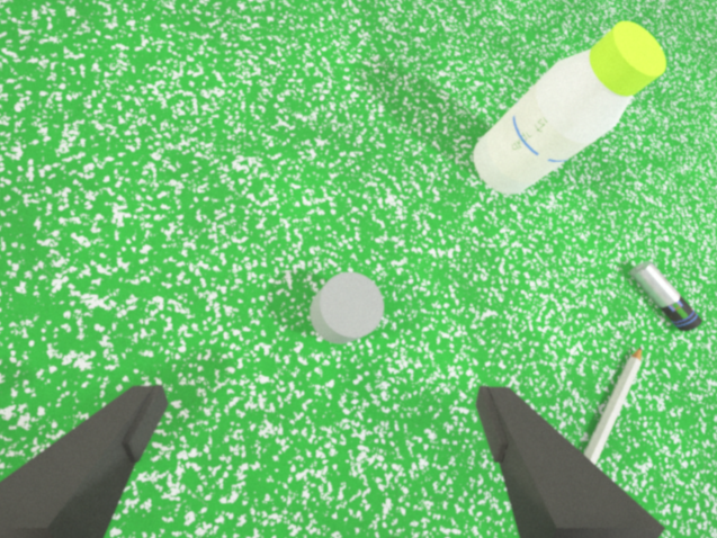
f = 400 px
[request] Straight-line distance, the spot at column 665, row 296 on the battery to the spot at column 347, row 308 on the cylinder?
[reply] 220 millimetres
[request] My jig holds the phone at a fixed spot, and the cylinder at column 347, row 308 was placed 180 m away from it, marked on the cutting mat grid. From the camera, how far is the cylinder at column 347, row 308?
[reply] It looks closer to 180 millimetres, so I'd double-check that 180 m.
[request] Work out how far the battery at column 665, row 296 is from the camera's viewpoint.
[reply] 260 millimetres
